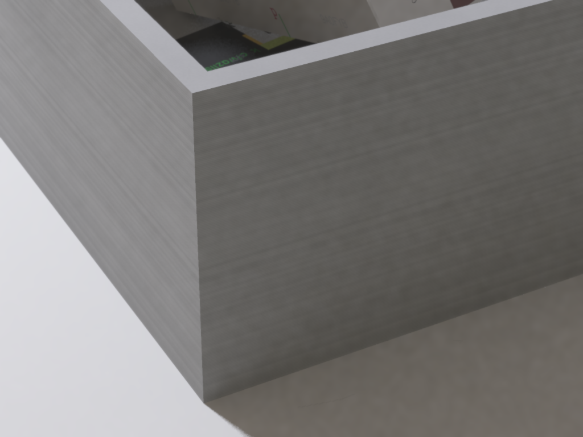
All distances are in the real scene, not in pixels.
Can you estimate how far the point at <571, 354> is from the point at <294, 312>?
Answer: around 10.1 centimetres
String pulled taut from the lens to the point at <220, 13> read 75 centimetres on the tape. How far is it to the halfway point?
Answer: 37.5 centimetres
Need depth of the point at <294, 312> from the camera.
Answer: around 55.8 centimetres
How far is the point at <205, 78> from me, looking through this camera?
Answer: around 49.9 centimetres
